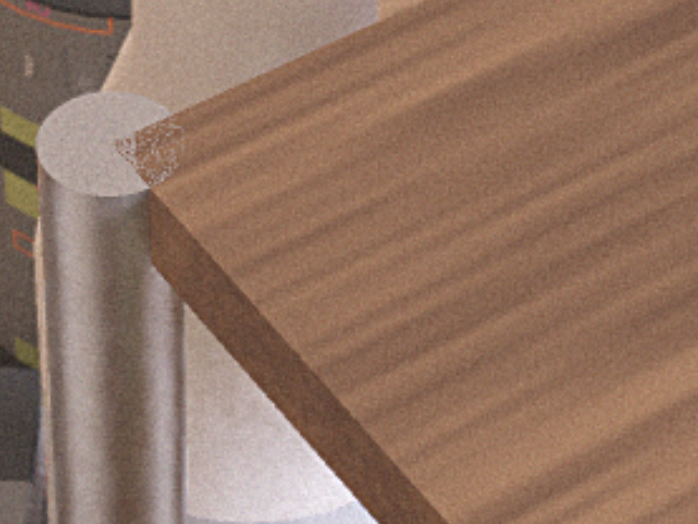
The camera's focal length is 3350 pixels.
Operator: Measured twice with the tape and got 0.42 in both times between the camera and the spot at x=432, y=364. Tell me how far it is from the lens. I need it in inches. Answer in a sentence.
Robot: That 0.42 in doesn't fit this picture. I'd estimate 12.9 in.
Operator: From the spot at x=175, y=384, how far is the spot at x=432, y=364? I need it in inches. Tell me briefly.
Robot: roughly 2 in
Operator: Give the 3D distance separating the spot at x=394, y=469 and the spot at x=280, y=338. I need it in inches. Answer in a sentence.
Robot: I get 0.8 in.
